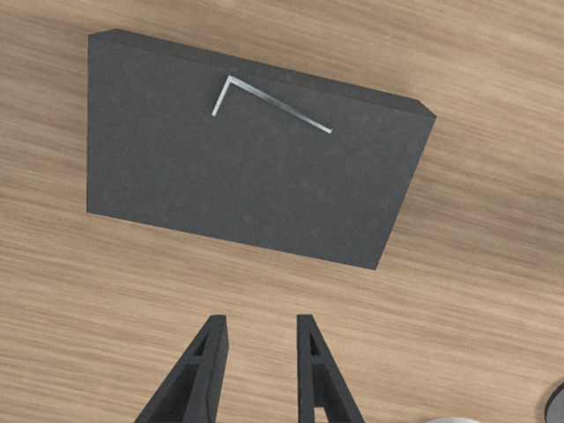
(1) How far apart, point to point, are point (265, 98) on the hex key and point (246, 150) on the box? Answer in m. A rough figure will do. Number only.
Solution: 0.03
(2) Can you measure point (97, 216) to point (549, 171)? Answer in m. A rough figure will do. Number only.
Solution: 0.27
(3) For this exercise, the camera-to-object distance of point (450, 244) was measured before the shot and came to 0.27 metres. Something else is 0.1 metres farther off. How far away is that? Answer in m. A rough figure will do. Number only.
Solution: 0.37
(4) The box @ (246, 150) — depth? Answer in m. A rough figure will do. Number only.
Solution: 0.21
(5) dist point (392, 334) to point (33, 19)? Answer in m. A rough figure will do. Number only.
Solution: 0.29
